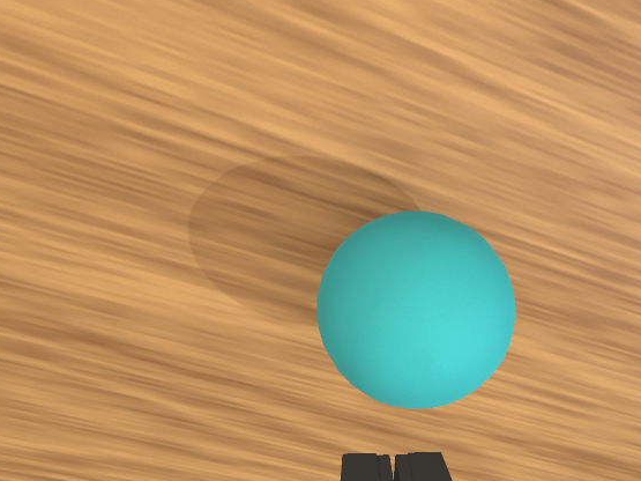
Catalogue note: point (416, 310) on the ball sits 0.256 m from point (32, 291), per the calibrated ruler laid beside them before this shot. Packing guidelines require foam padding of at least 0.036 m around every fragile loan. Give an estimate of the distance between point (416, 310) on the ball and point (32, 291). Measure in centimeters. It comes to 25.6 cm.
